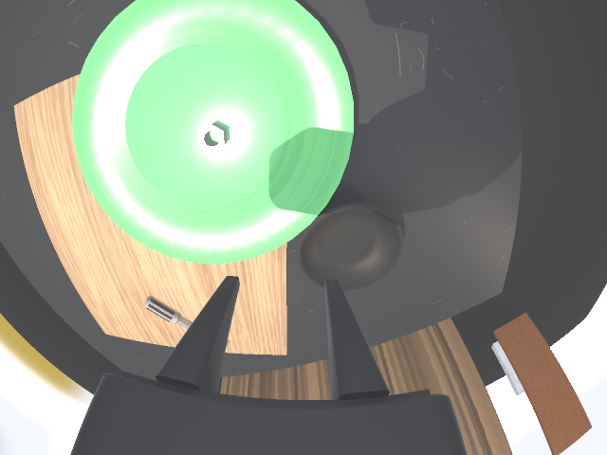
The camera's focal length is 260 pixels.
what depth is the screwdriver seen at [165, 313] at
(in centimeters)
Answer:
I'd estimate 27.9 cm.
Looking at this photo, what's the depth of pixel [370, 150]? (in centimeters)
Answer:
20.1 cm or so.
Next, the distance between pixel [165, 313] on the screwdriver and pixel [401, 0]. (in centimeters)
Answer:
40.9 cm
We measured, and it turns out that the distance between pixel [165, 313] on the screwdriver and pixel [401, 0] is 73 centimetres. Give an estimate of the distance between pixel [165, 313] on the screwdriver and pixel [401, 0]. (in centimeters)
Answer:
It's 73 cm.
